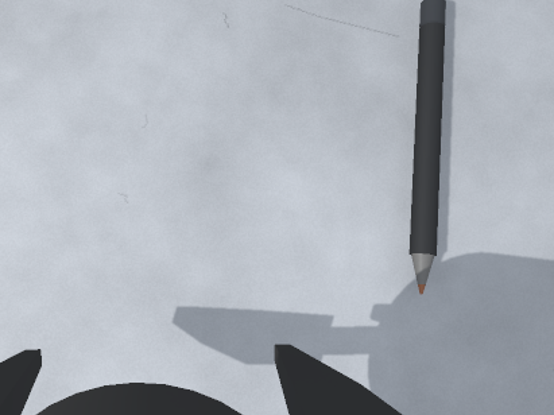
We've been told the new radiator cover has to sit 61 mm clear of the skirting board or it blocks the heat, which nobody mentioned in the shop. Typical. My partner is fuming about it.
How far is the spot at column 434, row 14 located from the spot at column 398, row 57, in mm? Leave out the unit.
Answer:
22
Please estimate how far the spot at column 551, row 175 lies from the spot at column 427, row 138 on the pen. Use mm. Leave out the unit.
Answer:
57
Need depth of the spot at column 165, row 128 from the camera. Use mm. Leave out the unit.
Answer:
237
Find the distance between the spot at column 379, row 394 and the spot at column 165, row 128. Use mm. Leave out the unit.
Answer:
138
